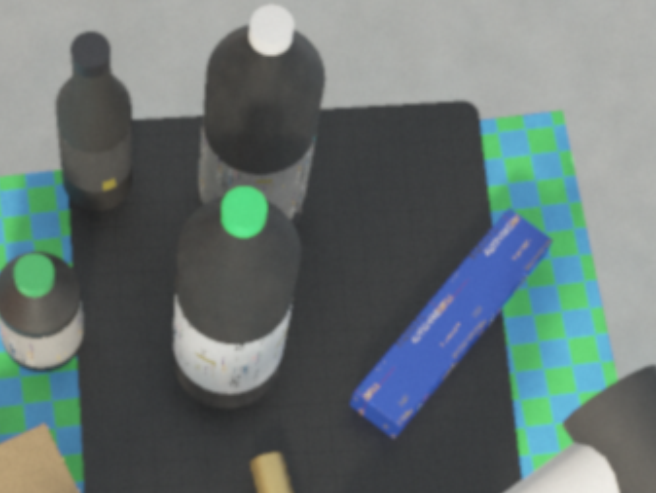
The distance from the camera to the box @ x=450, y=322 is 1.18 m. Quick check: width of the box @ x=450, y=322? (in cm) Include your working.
Distance from the camera ~ 118.0 cm (as stated)
Edges: (429, 304), (474, 341)
Size in pixels = sqrt((474 - 429)**2 + (341 - 304)**2) = 58 px
Focal length ~ 2030 px
Real size = distance from the camera * size in pixels / focal length = 118.0 * 58 / 2030 = 3.4 cm
